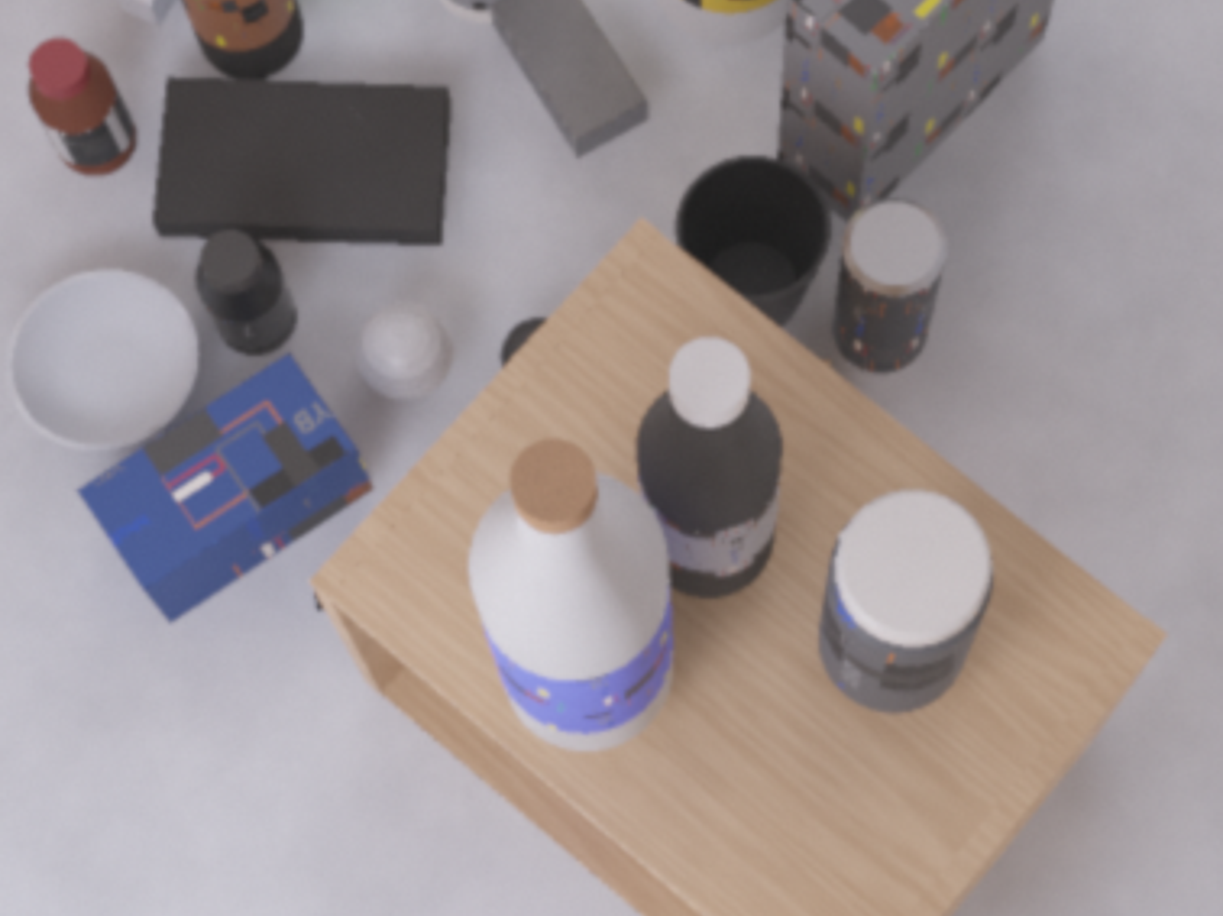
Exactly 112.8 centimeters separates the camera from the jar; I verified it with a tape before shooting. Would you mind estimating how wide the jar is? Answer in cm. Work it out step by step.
Distance from the camera ~ 112.8 cm (your figure)
Opposite edges: (827, 582), (981, 621)
Size in the image = sqrt((981 - 827)**2 + (621 - 582)**2) = 159 px
Focal length ~ 2790 px
Actual size = distance from the camera * size in the image / focal length = 112.8 * 159 / 2790 = 6.4 cm
